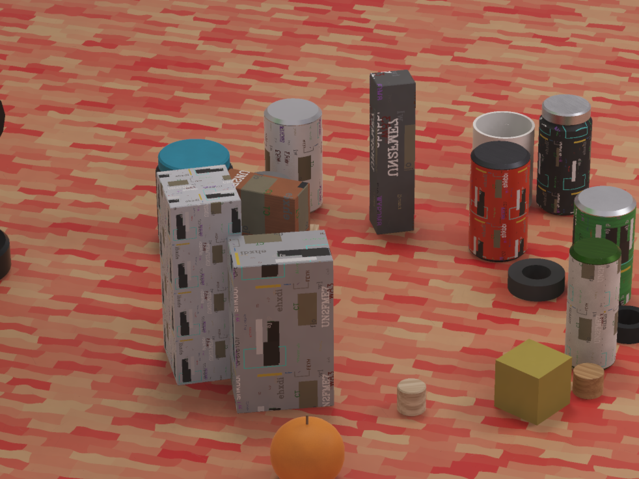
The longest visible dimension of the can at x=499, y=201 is 0.4 ft.
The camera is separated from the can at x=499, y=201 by 9.1 ft.
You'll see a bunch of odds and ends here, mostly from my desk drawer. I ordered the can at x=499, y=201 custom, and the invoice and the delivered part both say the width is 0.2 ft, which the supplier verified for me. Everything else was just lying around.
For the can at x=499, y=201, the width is 0.2 ft.
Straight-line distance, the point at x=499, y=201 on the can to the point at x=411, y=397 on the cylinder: 1 ft.
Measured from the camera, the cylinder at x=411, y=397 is 7.7 ft away.
